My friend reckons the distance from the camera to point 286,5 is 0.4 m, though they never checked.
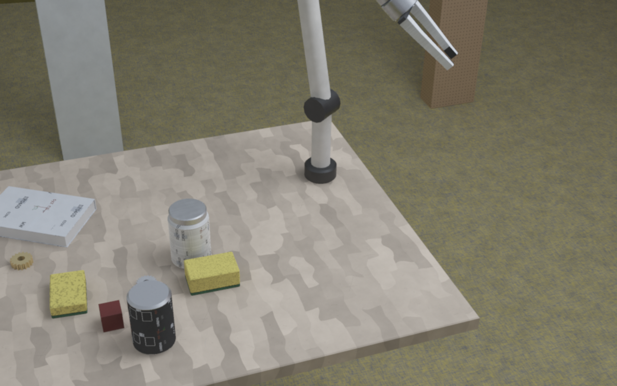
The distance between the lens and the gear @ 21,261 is 1.6 m.
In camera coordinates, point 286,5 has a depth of 4.7 m.
